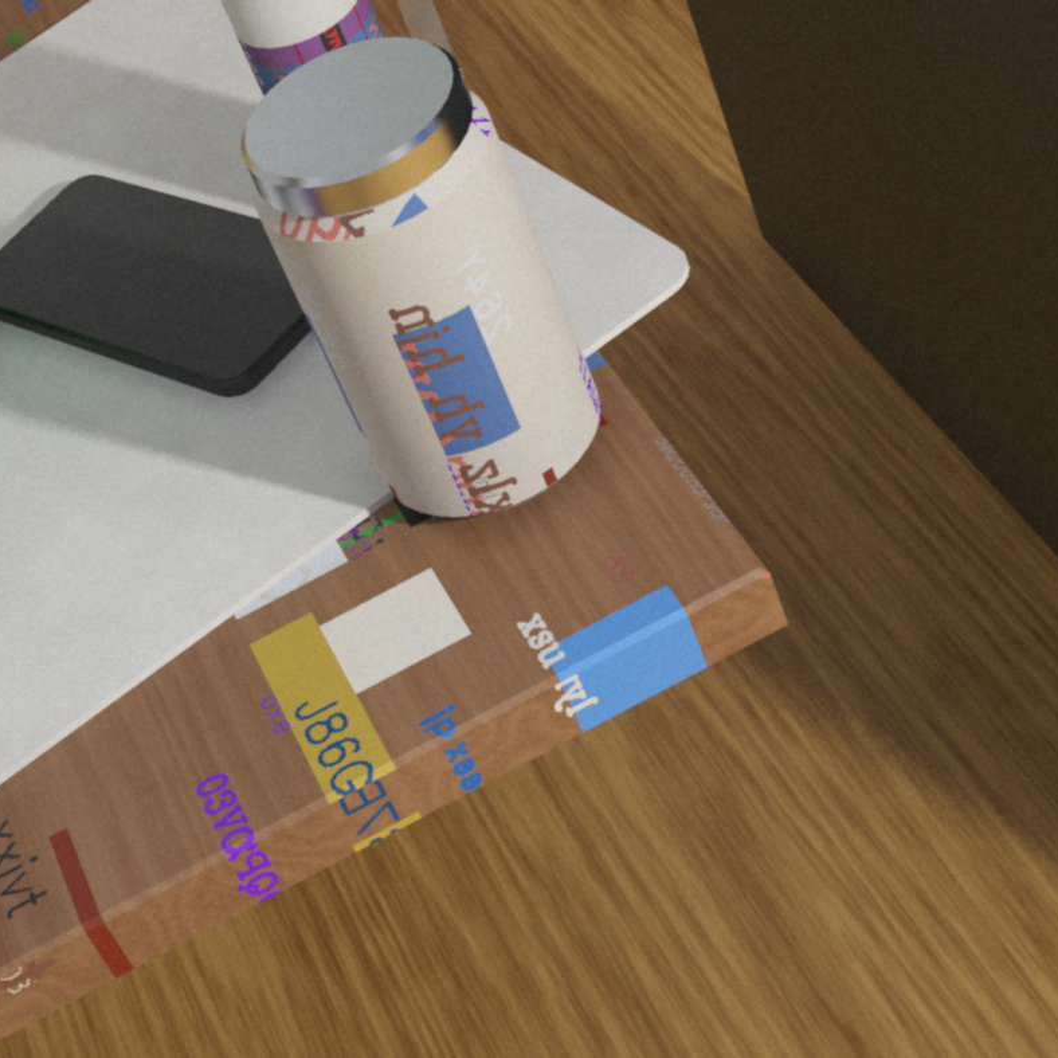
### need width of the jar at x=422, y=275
72 millimetres

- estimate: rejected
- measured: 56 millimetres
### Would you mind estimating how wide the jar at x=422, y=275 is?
56 millimetres

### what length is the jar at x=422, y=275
117 millimetres

